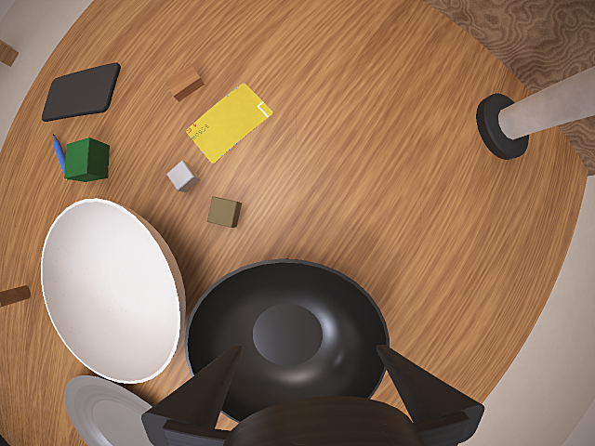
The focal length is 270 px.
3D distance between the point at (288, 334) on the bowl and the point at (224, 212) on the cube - 146 mm
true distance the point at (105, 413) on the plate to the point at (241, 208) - 396 mm
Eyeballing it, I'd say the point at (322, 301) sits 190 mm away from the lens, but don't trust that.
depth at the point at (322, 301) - 270 mm
